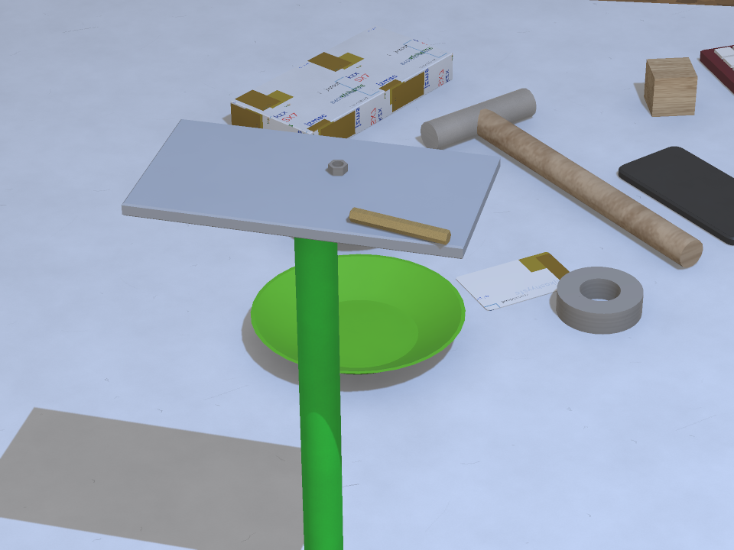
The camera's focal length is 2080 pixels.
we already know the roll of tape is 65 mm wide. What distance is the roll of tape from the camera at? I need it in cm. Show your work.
Actual size ≈ 6.5 cm (as stated)
Endpoints: (557, 298), (642, 302)
Size in the image = sqrt((642 - 557)^2 + (302 - 298)^2) = 85 px
Distance from the camera = focal length * actual size / size in the image = 2080 * 6.5 / 85 = 159.1 cm
